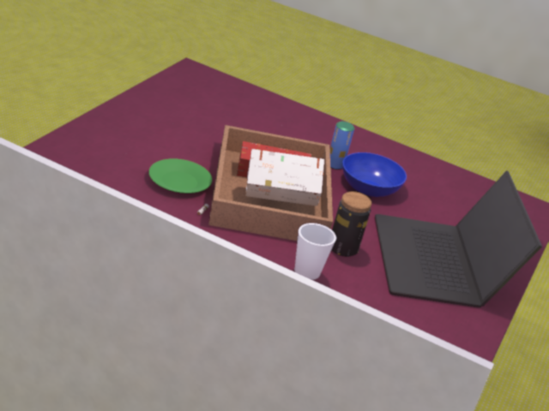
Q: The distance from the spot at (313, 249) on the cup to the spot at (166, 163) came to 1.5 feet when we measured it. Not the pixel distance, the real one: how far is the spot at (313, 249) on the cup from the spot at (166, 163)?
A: The segment joining the spot at (313, 249) on the cup and the spot at (166, 163) has a length of 1.5 feet.
